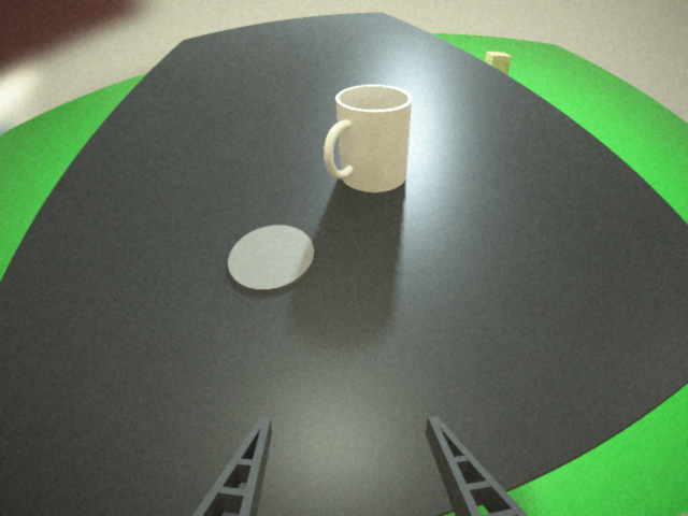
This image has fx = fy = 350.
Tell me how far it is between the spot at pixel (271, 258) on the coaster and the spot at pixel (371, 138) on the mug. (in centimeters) ~16.3 centimeters
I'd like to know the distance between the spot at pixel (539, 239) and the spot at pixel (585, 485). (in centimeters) ~84 centimeters
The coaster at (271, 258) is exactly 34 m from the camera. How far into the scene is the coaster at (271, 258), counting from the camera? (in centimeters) That 34 m doesn't fit this picture. I'd estimate 34 centimeters.
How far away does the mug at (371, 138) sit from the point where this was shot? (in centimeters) ~35.9 centimeters
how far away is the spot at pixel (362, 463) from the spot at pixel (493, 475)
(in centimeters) ~9.3 centimeters
